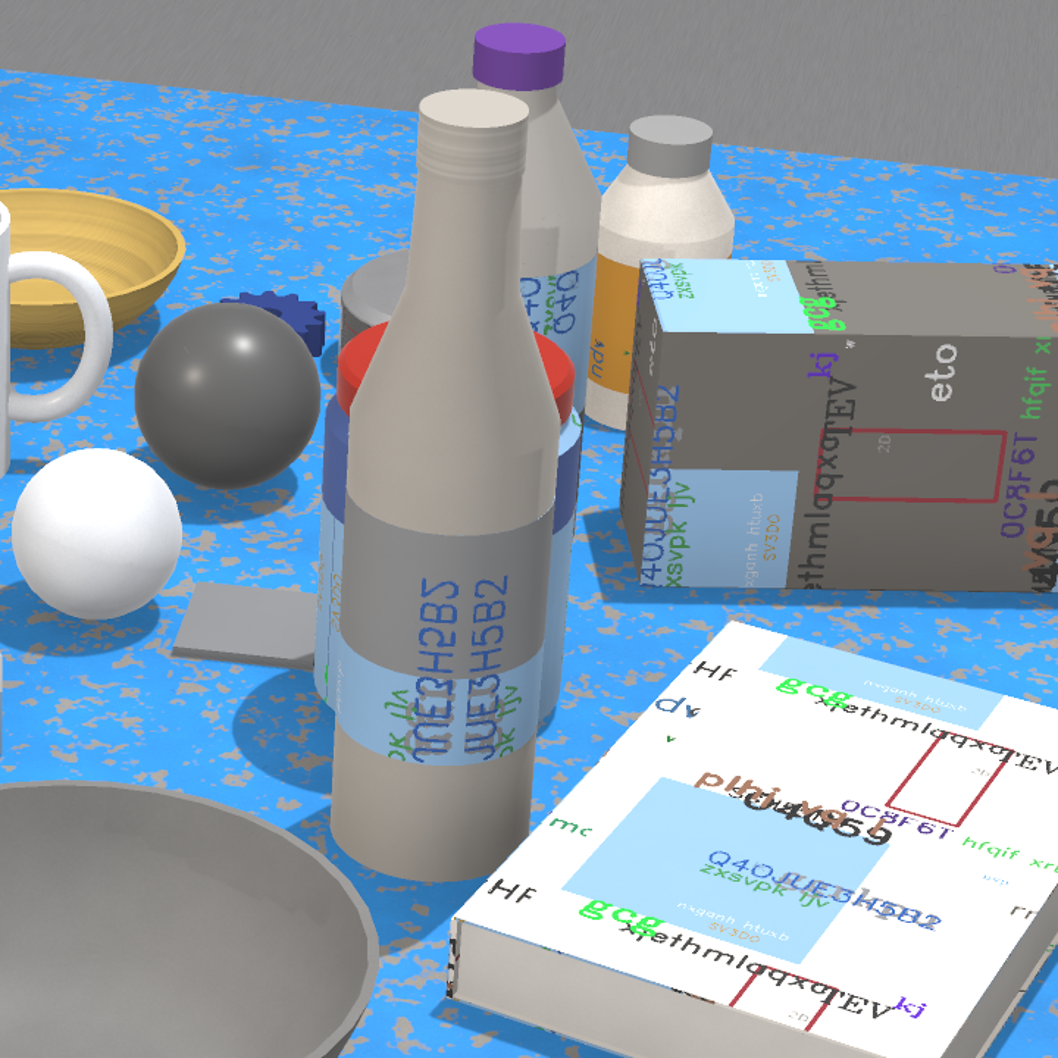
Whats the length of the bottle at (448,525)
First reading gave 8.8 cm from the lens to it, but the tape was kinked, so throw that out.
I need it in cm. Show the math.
Depth ≈ 102.1 cm
Opposite edges: (426, 881), (475, 90)
Apparent size = √((475 − 426)² + (881 − 90)²) = 793 px
Focal length ≈ 3590 px
True size = depth × apparent size ÷ focal length = 102.1 × 793 ÷ 3590 = 22.6 cm
